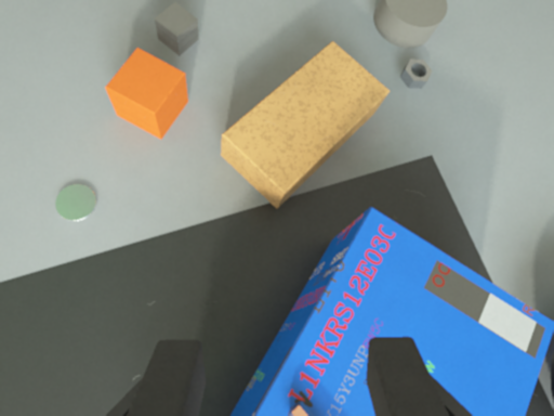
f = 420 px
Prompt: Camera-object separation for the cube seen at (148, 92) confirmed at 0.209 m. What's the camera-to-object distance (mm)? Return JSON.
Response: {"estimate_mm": 209}

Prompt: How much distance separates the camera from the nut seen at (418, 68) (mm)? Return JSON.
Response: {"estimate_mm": 269}

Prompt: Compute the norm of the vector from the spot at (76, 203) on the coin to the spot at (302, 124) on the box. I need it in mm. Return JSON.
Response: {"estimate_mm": 123}

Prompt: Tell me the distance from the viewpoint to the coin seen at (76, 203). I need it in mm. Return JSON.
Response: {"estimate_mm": 214}

